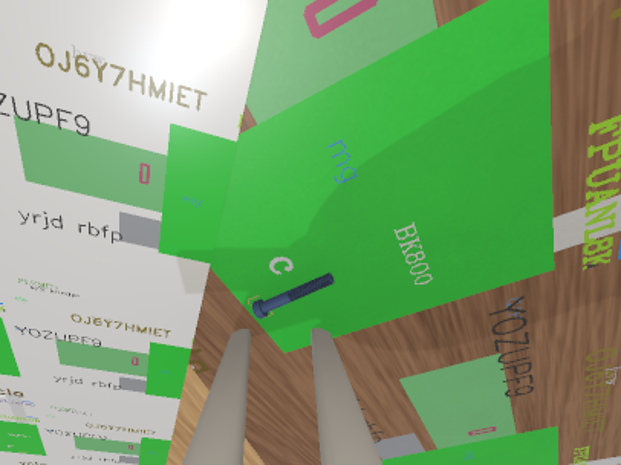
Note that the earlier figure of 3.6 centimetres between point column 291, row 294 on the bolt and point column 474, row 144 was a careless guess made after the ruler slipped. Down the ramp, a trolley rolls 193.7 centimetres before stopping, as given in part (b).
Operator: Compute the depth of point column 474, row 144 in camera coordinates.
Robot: 7.2 centimetres.
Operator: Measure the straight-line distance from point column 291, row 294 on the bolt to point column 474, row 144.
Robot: 4.9 centimetres.
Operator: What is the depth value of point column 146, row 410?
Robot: 12 centimetres.
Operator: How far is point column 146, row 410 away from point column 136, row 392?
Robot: 1.3 centimetres.
